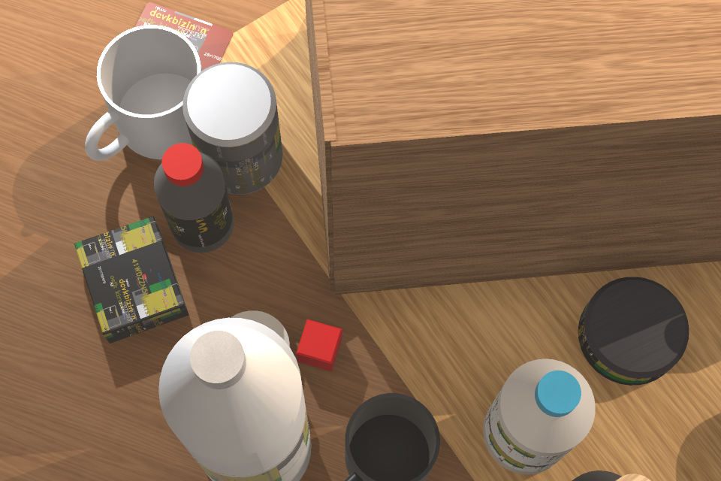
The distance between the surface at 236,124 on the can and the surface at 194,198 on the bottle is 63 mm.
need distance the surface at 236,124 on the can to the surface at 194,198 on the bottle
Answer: I get 63 mm.
